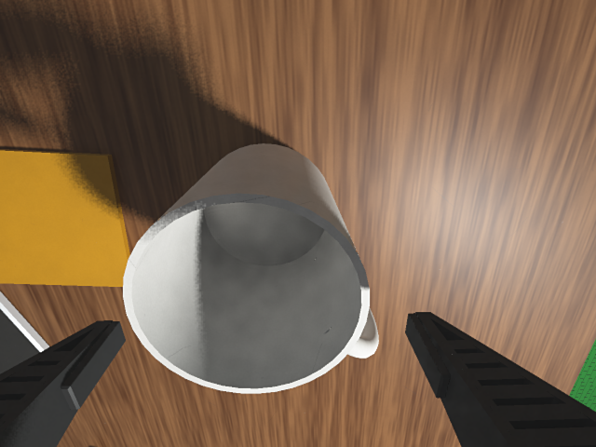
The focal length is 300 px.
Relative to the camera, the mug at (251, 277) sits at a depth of 20.1 cm.
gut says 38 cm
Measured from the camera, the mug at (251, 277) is 20.1 cm away.
